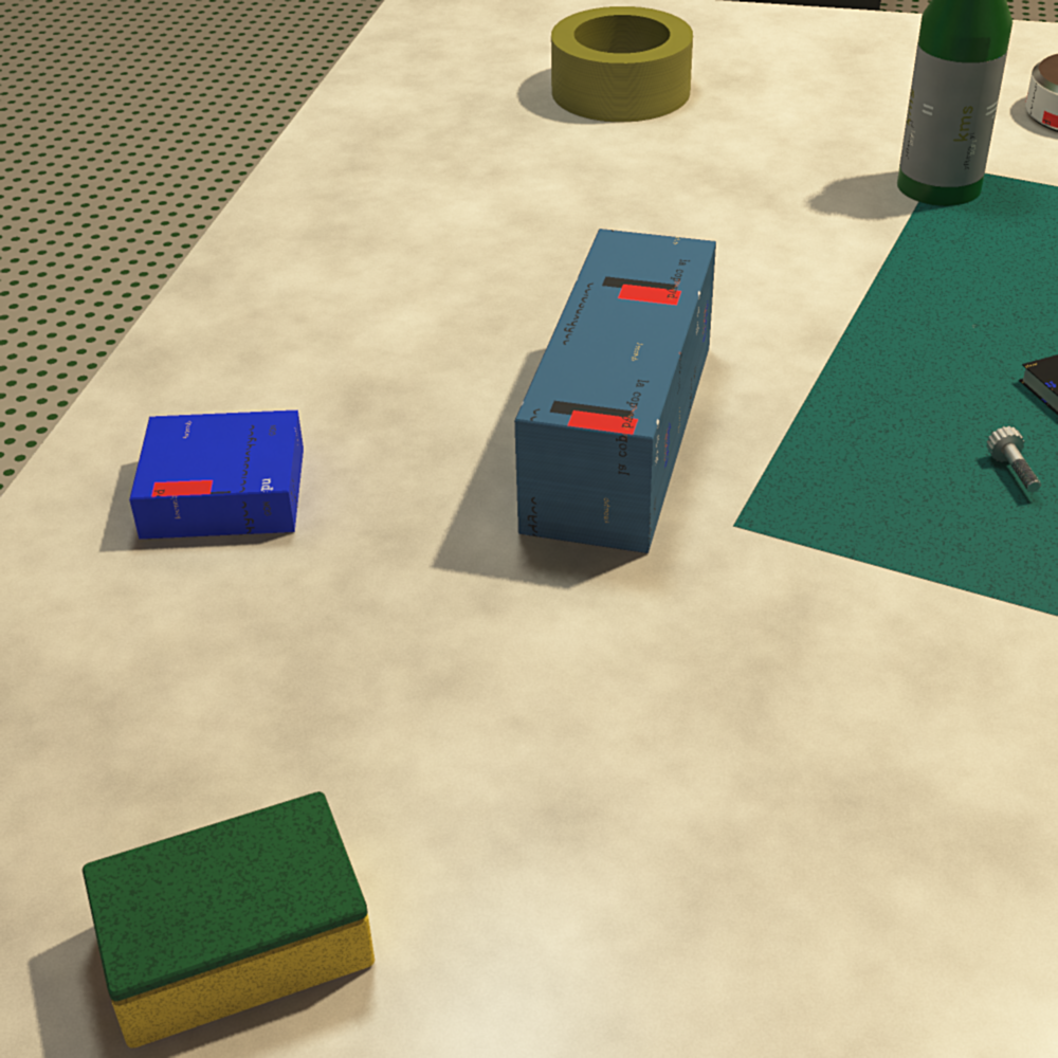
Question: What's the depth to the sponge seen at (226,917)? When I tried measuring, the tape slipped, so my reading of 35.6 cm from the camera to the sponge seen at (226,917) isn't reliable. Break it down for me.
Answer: Physical size ≈ 10.0 cm
Edge pixels: (100, 958), (354, 874)
Size in the image = √((354 − 100)² + (958 − 874)²) = 268 px
Focal length ≈ 1530 px
Depth = focal length × physical size / size in the image = 1530 × 10.0 / 268 = 57.1 cm
